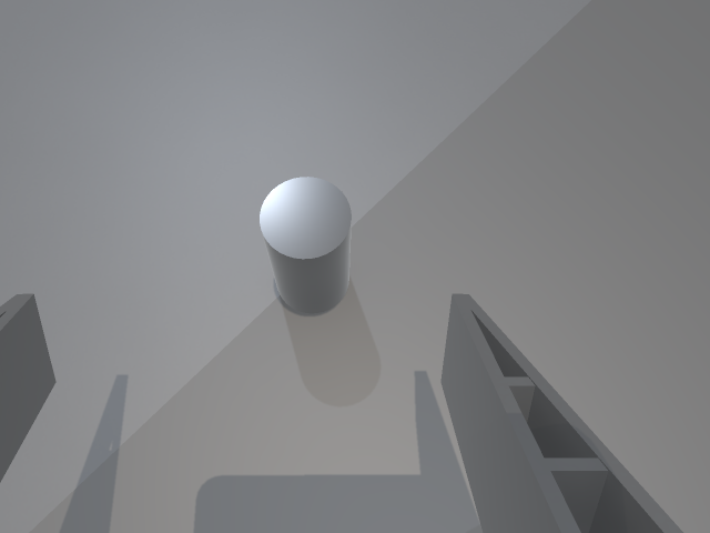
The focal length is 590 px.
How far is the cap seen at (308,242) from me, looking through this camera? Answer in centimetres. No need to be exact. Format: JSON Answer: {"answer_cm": 11}
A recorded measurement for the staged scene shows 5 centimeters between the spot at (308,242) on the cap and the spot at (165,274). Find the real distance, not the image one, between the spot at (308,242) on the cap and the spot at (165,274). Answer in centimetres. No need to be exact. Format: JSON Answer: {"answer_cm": 5}
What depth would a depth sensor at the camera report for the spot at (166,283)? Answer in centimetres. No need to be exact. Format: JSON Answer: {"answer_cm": 14}
